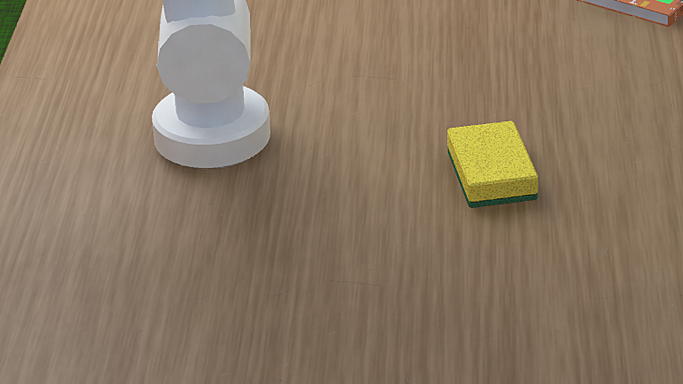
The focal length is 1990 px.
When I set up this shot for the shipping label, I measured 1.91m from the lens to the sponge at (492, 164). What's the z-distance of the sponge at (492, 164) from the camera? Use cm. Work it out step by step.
Depth = 191.0 cm, as given
So the depth is 191.0 cm.
